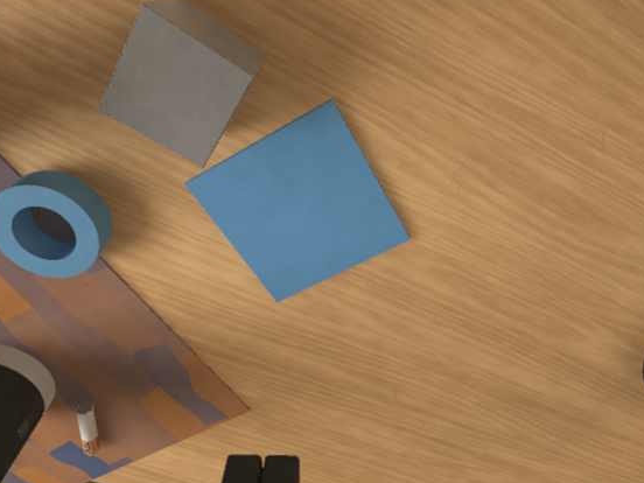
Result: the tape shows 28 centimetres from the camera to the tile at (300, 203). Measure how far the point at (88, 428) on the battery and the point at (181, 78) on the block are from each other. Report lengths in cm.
27.9 cm
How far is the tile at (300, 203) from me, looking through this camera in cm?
28 cm
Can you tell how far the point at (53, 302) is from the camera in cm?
32 cm
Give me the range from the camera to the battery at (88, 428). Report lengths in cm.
36.3 cm
